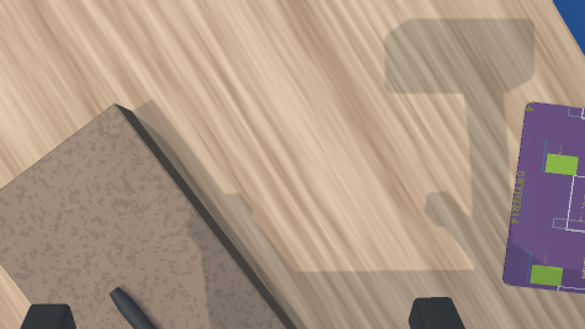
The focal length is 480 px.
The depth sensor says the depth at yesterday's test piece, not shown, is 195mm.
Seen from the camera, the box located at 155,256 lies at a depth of 187mm.
